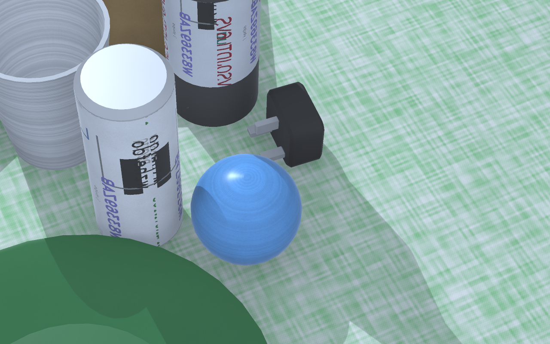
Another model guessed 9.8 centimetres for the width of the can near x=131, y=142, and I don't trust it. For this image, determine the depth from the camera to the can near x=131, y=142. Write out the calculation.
Real span ≈ 5.2 cm
Edges: (83, 148), (178, 142)
Span in pixels = √((178 − 83)² + (148 − 142)²) = 95 px
Focal length ≈ 1170 px
Distance from the camera = focal length × real span / span in pixels = 1170 × 5.2 / 95 = 64.0 cm
